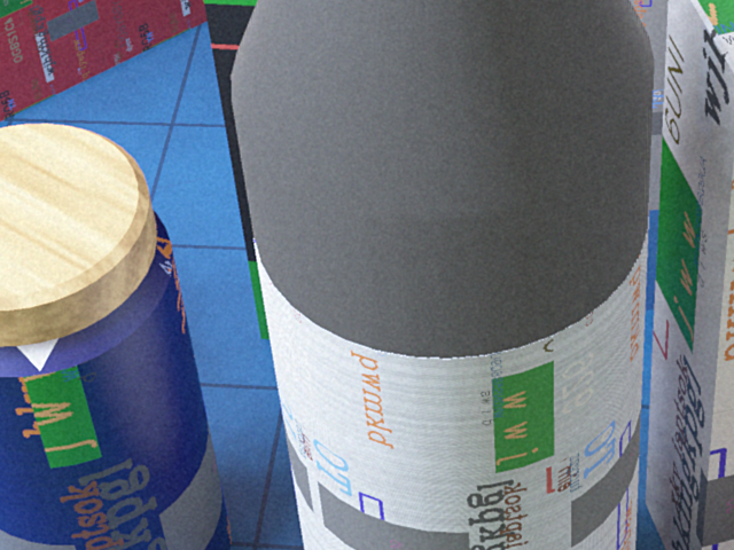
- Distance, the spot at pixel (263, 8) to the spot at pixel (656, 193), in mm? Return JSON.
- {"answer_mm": 209}
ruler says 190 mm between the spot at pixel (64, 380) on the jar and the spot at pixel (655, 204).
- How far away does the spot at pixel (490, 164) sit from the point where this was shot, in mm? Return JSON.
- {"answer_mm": 339}
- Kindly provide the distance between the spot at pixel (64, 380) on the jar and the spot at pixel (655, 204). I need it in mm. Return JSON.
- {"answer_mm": 190}
